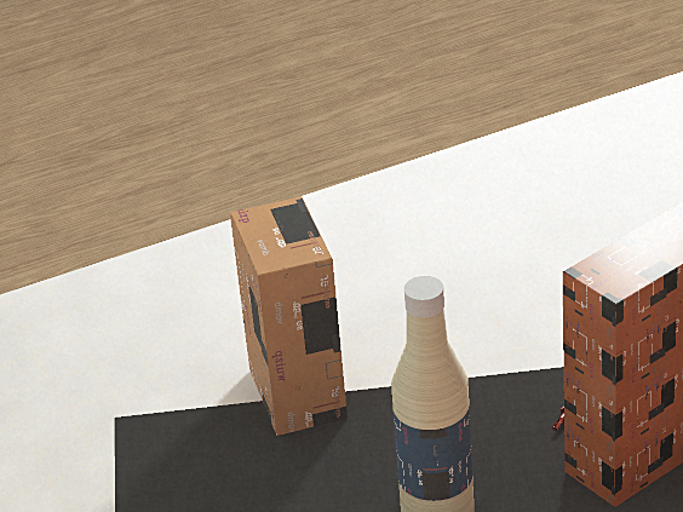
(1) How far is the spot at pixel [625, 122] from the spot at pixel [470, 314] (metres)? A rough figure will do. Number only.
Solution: 0.3
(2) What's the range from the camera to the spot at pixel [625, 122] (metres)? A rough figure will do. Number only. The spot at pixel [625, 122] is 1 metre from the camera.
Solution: 1
